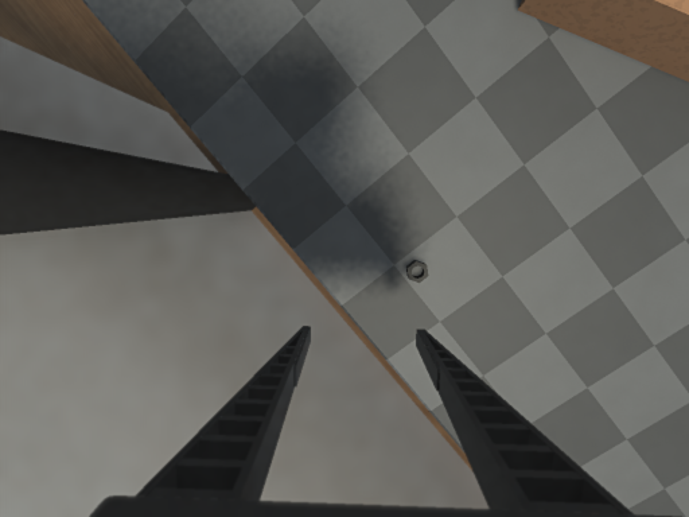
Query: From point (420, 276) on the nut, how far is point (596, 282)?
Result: 11.6 cm.
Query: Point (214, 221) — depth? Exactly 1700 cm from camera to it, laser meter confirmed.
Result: About 61.1 cm, going by the photo. Is 1700 cm a typo?
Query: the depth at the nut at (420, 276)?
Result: 21.4 cm.
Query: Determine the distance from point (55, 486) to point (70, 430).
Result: 3.3 cm.
